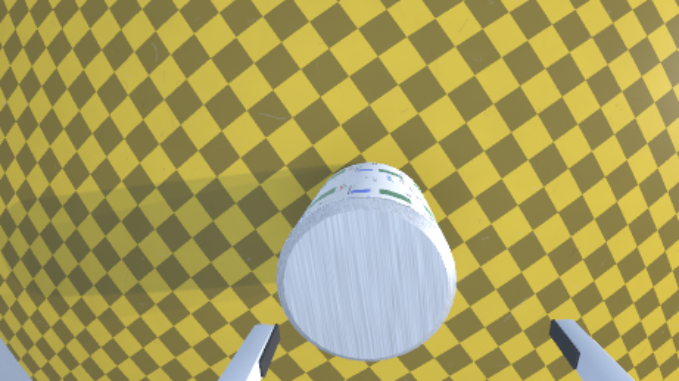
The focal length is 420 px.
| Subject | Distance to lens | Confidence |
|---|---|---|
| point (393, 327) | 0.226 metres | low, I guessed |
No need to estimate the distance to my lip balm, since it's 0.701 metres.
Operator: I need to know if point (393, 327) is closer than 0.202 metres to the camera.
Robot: yes
